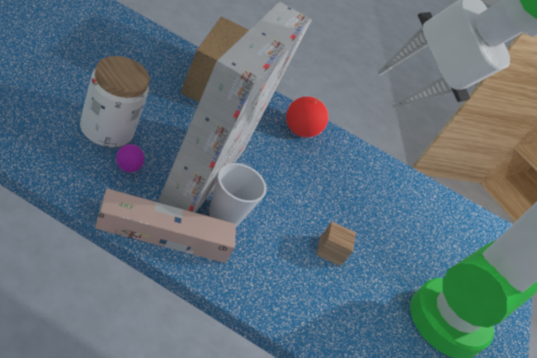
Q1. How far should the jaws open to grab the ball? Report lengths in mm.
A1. 41 mm

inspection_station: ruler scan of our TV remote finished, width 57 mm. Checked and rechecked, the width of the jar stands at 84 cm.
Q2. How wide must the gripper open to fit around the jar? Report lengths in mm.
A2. About 84 mm, going by the photo. Is 84 cm a typo?

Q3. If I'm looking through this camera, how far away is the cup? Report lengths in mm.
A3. Close to 976 mm.

